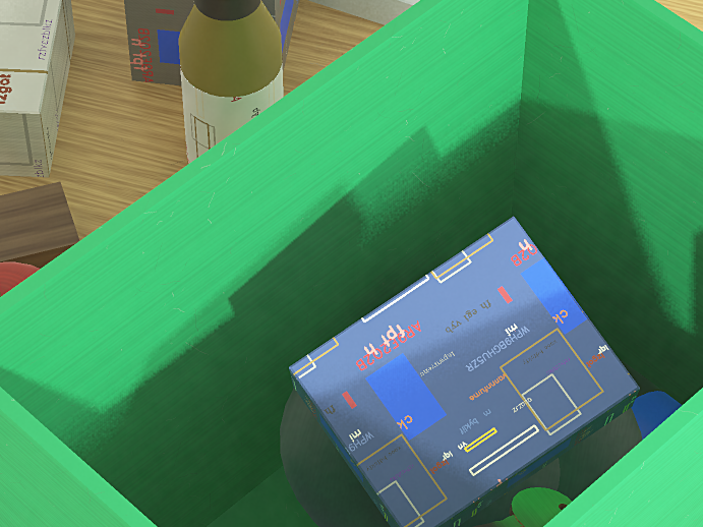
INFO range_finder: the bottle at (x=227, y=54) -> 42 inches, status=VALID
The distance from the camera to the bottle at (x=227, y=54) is 42 inches.
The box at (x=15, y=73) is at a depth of 44.7 inches.
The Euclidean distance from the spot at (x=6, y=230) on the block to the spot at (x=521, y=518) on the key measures 12.8 inches.
